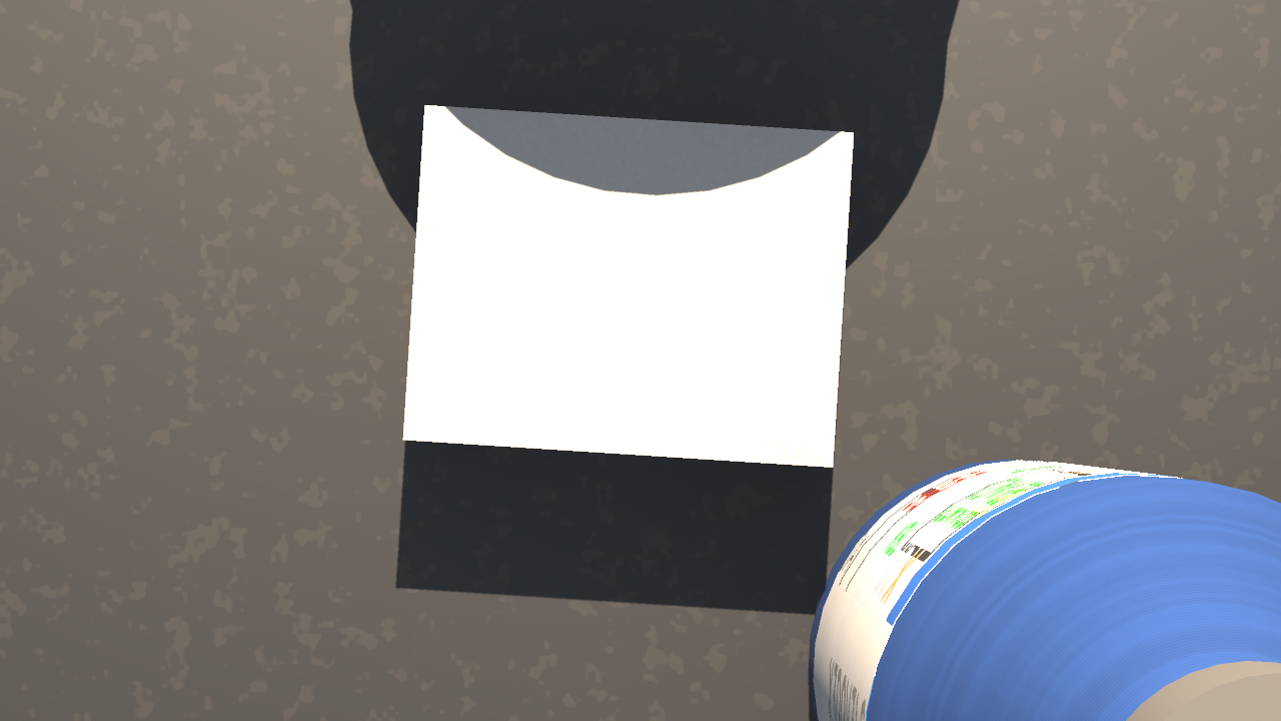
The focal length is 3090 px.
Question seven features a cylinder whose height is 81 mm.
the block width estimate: 60 mm.
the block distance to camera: 430 mm.
